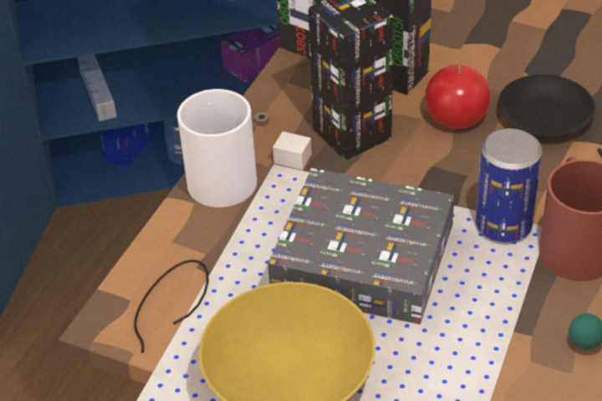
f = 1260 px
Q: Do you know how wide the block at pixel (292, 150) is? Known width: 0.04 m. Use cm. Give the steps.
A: Real size = 4.0 cm, as given
Answer: 4.0 cm
